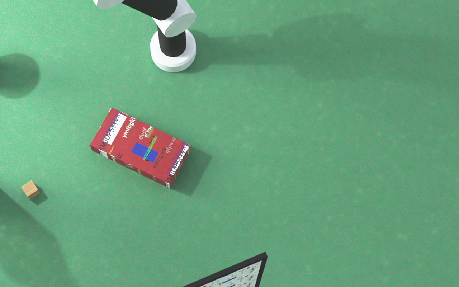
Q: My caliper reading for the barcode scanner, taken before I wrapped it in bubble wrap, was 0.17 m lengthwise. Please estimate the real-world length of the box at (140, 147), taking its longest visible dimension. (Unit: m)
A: Approximately 0.17 m.
